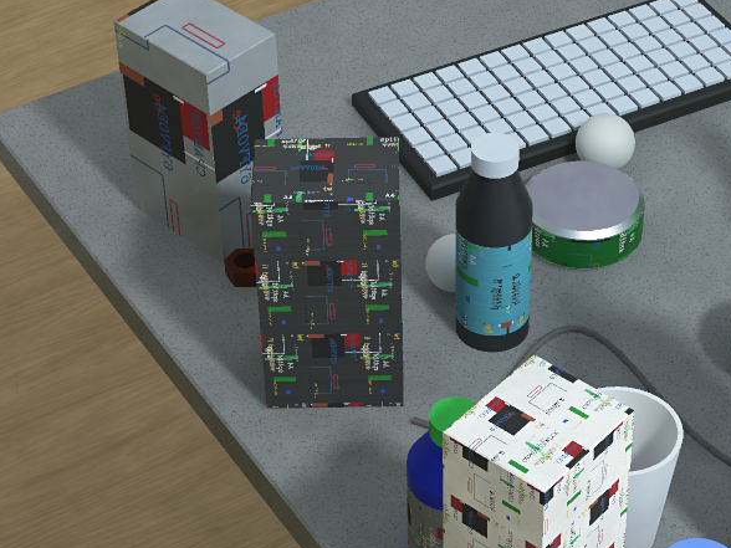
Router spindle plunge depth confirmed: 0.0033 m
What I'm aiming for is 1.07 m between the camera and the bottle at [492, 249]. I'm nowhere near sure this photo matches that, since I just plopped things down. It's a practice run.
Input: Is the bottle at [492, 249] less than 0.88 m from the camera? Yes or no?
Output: no
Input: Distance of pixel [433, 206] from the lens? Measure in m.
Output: 1.56 m
